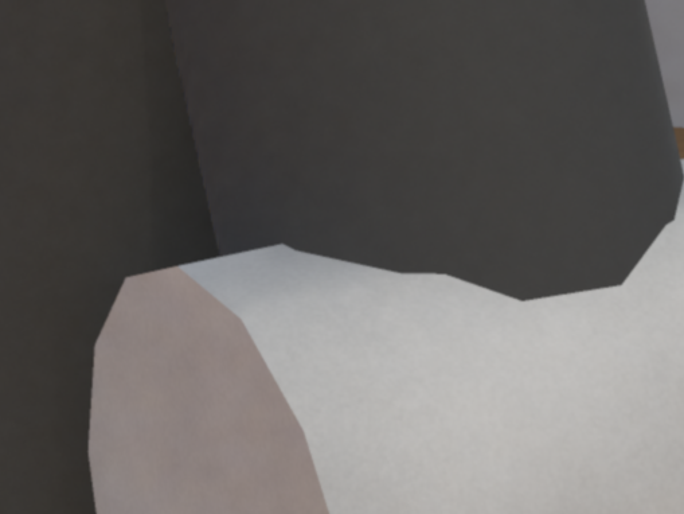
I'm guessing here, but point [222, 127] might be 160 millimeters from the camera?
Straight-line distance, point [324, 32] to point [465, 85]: 19 millimeters.
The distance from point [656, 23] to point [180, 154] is 2441 millimeters.
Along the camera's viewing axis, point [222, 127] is 436 millimeters out.
